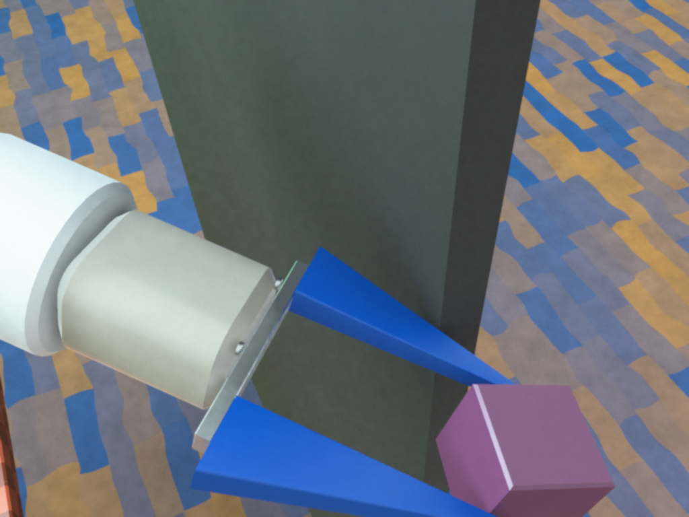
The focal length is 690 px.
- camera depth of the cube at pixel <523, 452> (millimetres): 224
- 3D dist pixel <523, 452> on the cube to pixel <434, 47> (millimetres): 130
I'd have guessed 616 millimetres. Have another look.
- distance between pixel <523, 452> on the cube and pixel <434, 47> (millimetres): 130
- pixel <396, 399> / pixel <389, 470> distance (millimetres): 159
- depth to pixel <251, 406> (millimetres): 225
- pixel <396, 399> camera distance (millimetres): 382
